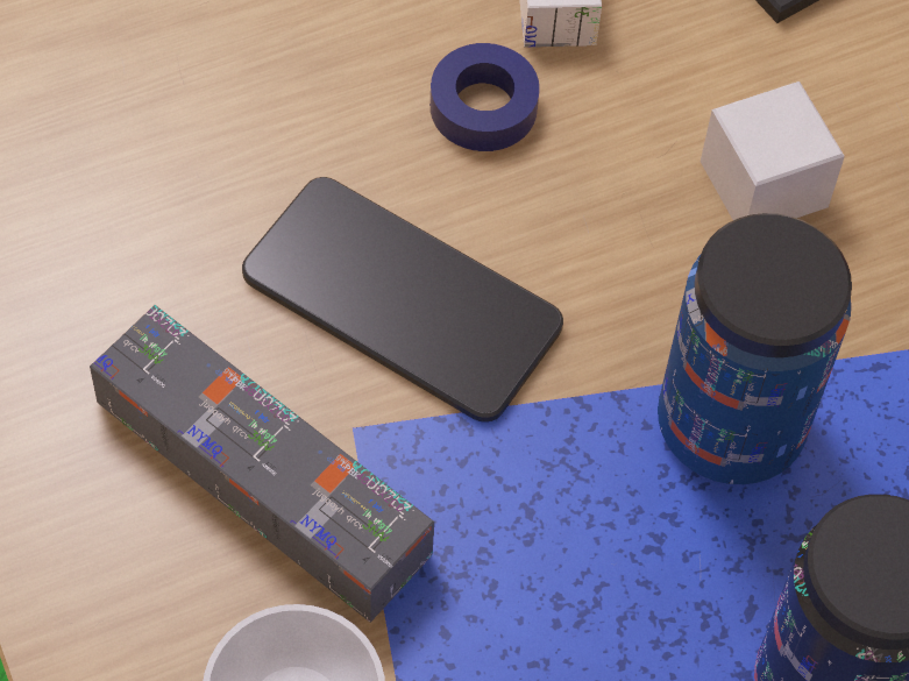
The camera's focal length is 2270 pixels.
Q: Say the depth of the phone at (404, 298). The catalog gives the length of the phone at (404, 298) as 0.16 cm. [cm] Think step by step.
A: 0.16 cm can't be right, so I'll go by the picture.
Actual span ≈ 15.8 cm
Endpoints: (276, 221), (531, 373)
Apparent span = √((531 − 276)² + (373 − 221)²) = 297 px
Depth = focal length × actual span ÷ apparent span = 2270 × 15.8 ÷ 297 = 120.8 cm
